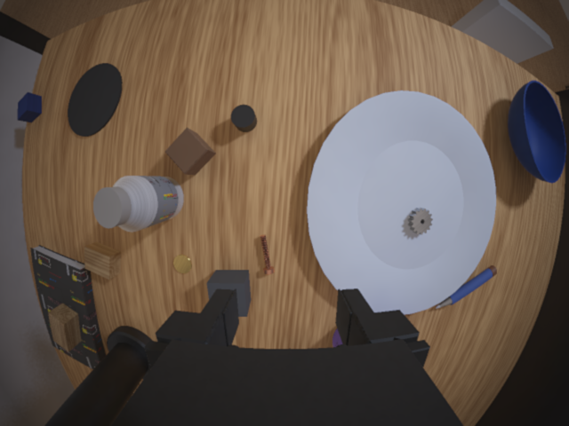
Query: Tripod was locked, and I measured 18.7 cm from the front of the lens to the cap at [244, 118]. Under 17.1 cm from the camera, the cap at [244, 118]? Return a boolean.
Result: False
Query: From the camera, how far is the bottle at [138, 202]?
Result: 14.3 cm
